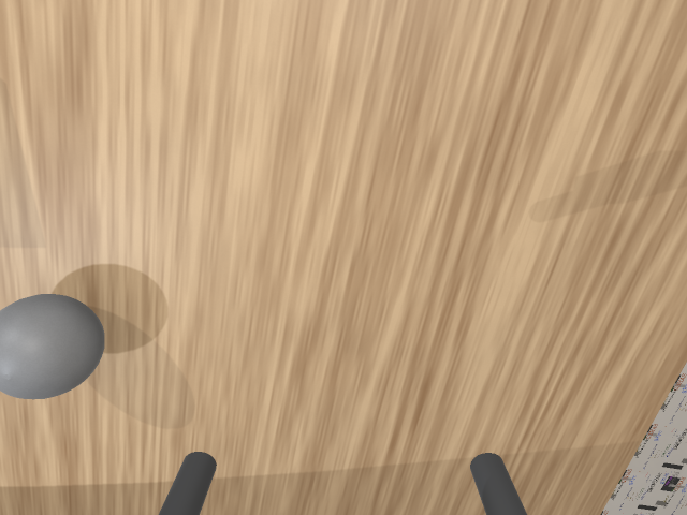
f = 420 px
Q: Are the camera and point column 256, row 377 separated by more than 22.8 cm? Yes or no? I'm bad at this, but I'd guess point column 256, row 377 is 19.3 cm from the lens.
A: yes
